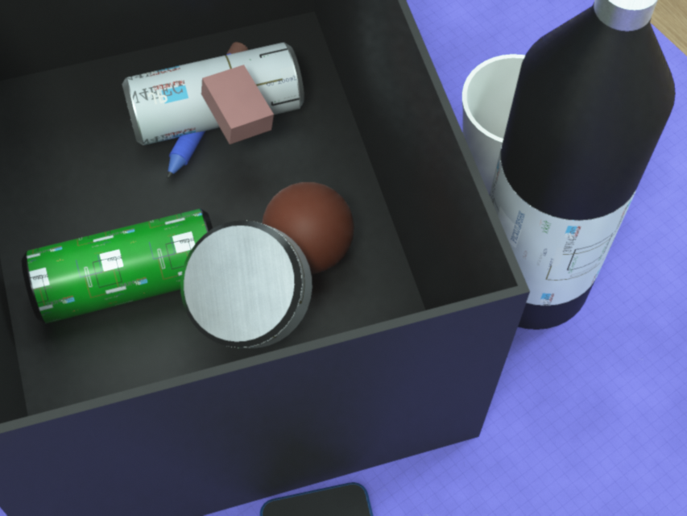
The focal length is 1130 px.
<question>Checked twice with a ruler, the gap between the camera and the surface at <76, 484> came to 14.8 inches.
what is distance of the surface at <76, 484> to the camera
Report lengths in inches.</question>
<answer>14.8 inches.</answer>
